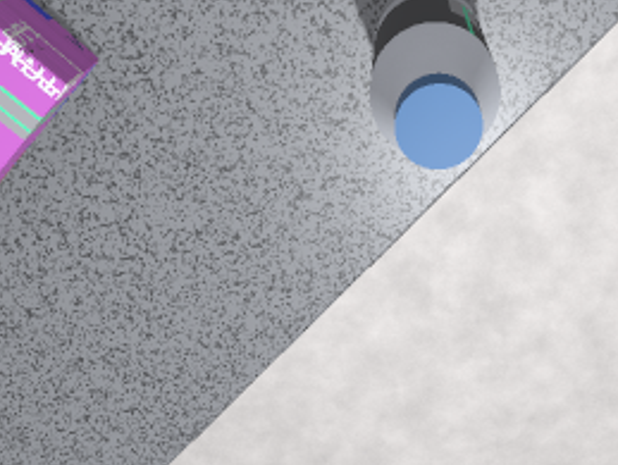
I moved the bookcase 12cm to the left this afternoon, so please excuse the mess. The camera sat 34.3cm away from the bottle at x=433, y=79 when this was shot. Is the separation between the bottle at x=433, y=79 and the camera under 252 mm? No
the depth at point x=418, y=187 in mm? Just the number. 505
